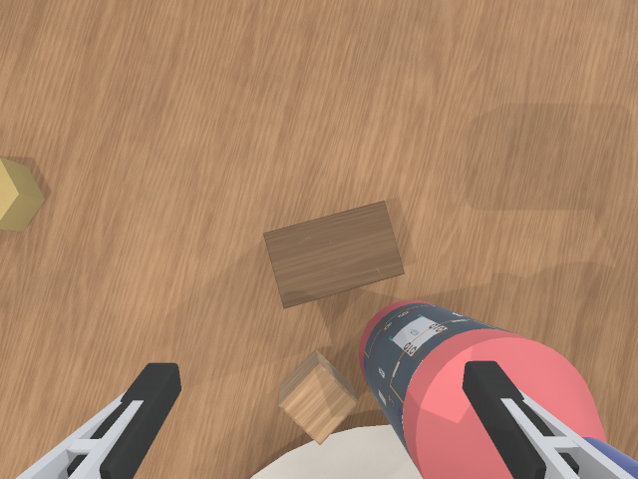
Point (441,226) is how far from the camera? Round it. 23 centimeters
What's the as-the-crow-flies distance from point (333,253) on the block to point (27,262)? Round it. 18 centimeters
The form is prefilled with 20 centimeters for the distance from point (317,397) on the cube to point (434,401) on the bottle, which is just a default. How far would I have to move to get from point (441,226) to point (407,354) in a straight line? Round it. 11 centimeters
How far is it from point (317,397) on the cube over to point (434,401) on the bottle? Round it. 8 centimeters
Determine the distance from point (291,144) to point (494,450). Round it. 18 centimeters
